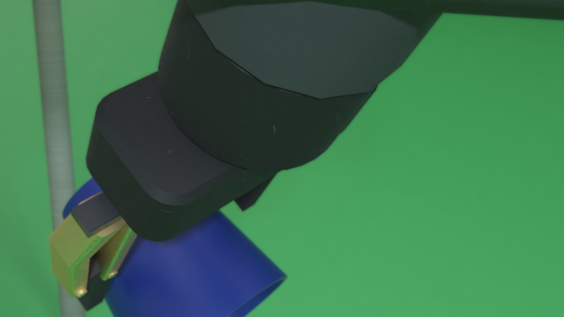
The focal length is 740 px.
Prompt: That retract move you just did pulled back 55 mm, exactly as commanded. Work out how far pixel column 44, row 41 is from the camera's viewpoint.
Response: 760 mm

